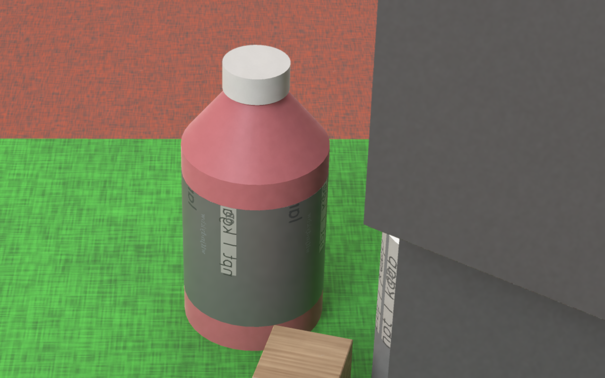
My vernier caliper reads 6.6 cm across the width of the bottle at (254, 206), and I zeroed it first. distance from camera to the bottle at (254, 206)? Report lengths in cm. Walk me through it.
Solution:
True size ≈ 6.6 cm (as stated)
Endpoints: (182, 197), (327, 197)
Apparent size = 327 − 182 = 145 px
Focal length ≈ 1470 px
Depth = focal length × true size / apparent size = 1470 × 6.6 / 145 = 66.9 cm
